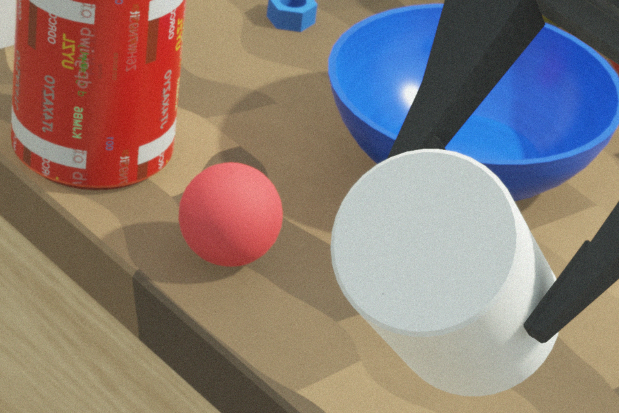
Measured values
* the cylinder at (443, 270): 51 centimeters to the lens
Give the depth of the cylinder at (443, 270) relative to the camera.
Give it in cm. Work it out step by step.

Depth = 51.0 cm (as stated)
Answer: 51.0 cm
